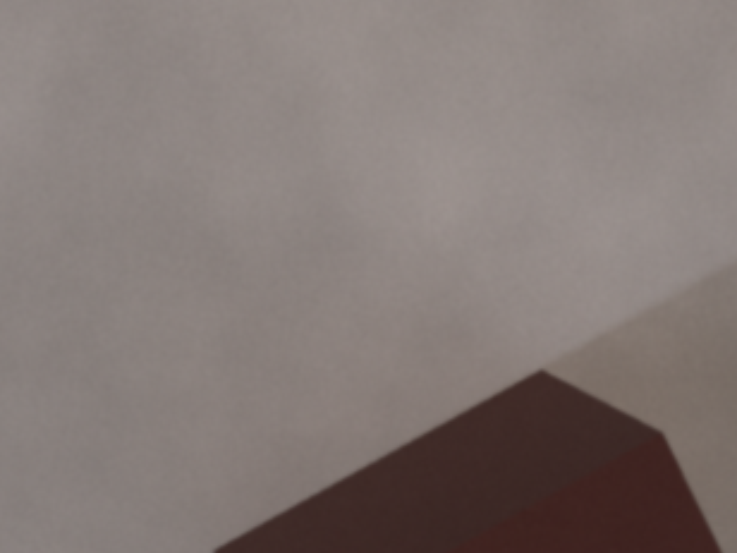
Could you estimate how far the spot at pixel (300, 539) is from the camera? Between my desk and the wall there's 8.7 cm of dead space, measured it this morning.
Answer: About 19 cm
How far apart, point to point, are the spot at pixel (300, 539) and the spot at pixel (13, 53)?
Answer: About 9.7 cm
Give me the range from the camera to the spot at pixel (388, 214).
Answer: About 20.8 cm
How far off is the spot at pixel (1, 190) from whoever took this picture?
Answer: About 19.9 cm
